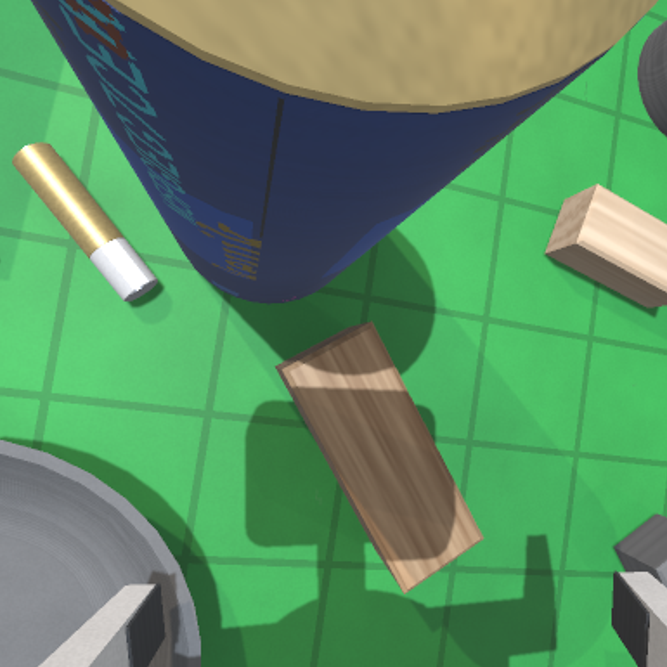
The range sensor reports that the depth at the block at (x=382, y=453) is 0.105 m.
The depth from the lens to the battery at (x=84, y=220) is 0.115 m.
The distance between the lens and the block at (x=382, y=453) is 0.105 m.
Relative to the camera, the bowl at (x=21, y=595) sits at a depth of 0.115 m.
